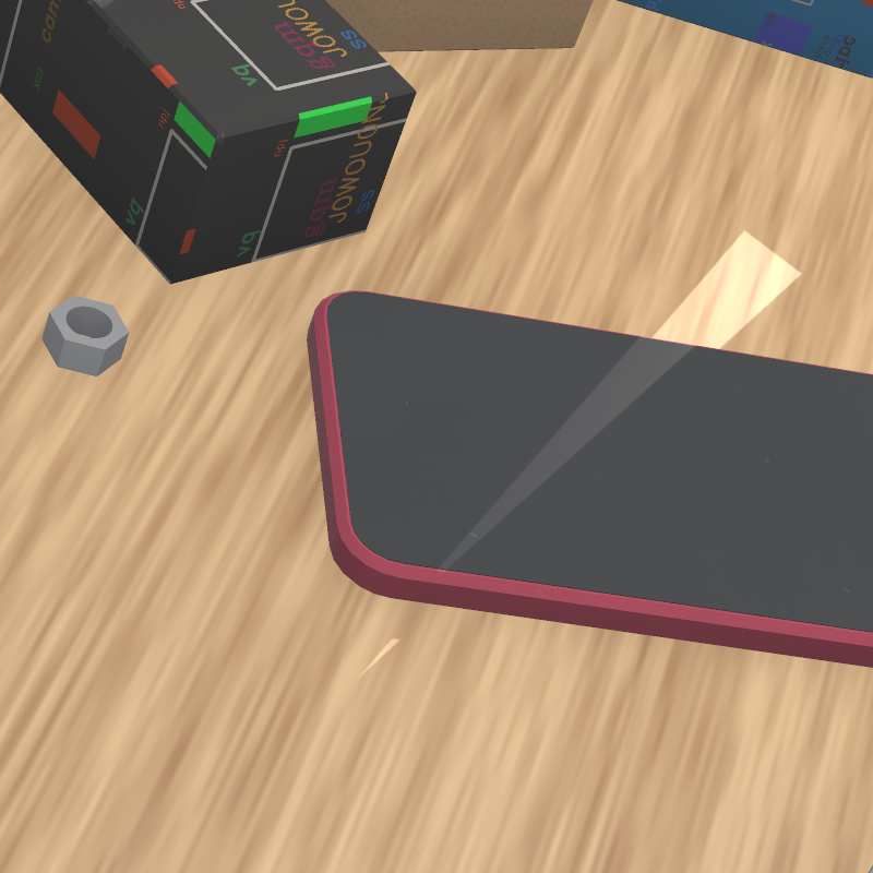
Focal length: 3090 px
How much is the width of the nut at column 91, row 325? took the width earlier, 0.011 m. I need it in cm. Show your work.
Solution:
Real size = 1.1 cm (from the question)
No estimate is needed, so the answer is 1.1 cm.
